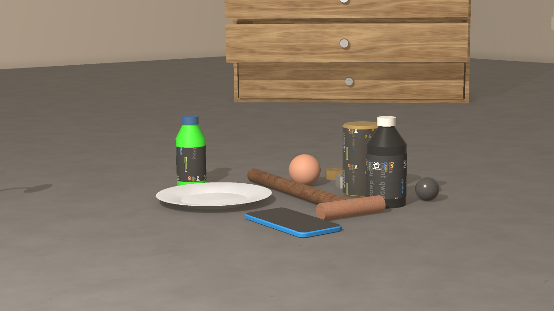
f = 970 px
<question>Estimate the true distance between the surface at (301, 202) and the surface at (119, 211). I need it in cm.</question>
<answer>29.5 cm</answer>
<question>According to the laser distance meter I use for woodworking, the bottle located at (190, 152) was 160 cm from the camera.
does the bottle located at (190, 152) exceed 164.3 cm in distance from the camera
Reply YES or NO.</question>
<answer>NO</answer>
